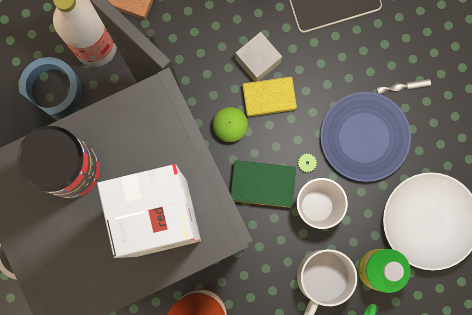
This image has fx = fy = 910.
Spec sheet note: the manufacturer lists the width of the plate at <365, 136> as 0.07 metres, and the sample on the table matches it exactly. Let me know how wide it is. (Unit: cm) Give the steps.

Physical size = 7.0 cm (as stated)
So the width is 7.0 cm.
